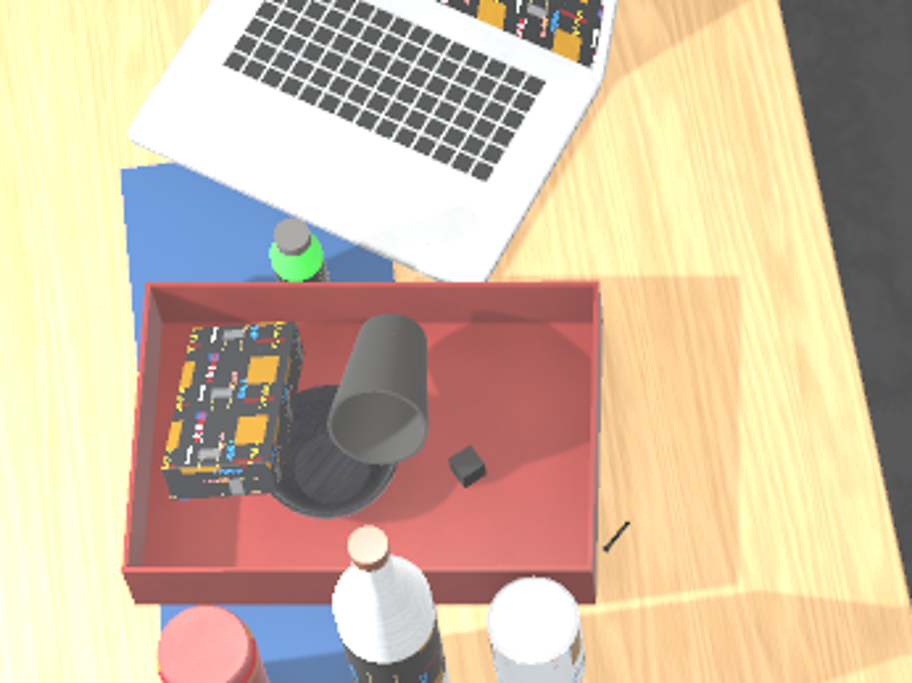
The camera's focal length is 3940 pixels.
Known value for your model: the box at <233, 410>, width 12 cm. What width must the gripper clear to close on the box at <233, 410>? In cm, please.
12 cm
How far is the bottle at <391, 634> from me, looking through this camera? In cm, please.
around 367 cm
